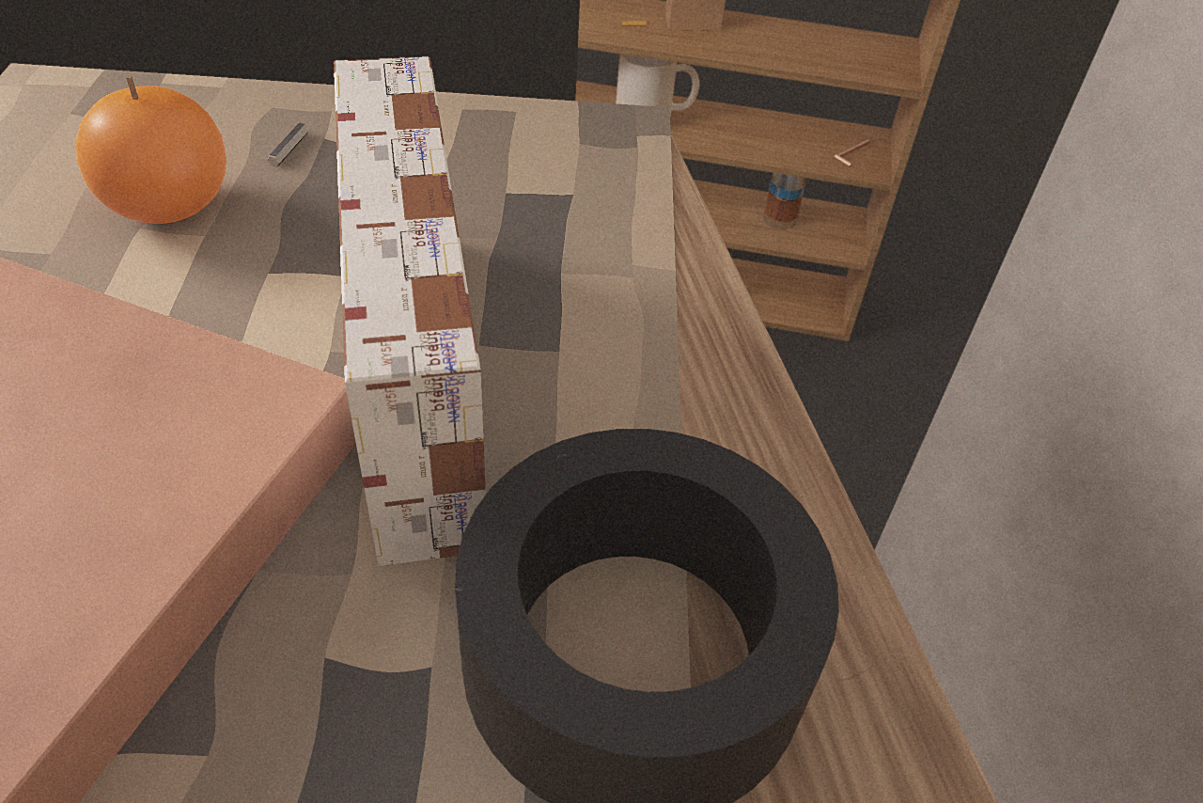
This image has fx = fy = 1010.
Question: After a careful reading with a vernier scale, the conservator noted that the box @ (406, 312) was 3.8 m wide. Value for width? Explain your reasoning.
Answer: 3.8 m can't be right, so I'll go by the picture.
Distance from the camera ≈ 30.0 cm
Opposite edges: (342, 314), (470, 307)
Span in pixels = √((470 - 342)² + (314 - 307)²) = 128 px
Actual span = distance from the camera × span in pixels / focal length = 30.0 × 128 / 1010 = 3.8 cm
